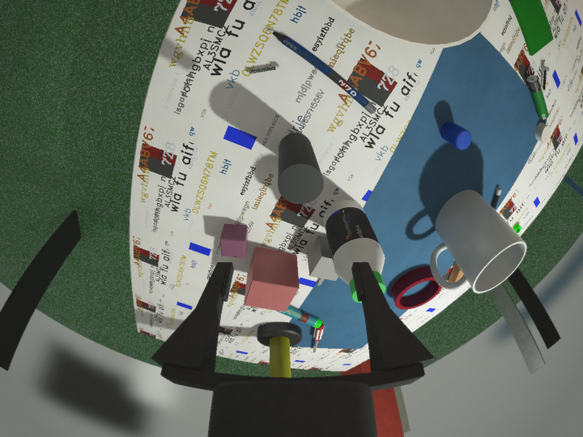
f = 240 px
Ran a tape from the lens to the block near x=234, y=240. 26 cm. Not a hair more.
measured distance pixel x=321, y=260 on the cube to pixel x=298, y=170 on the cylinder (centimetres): 14
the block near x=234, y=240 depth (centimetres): 26
